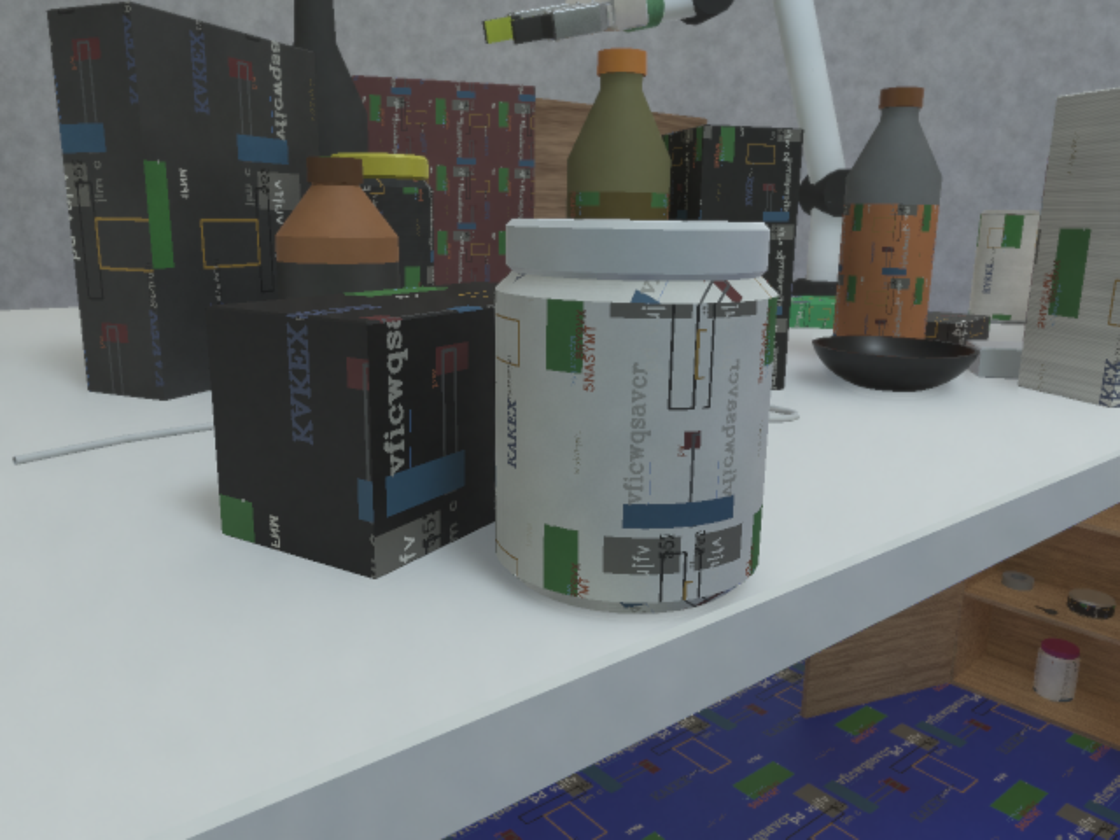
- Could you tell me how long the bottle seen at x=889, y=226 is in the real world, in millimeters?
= 175
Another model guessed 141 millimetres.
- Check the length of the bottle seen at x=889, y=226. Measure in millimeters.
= 175
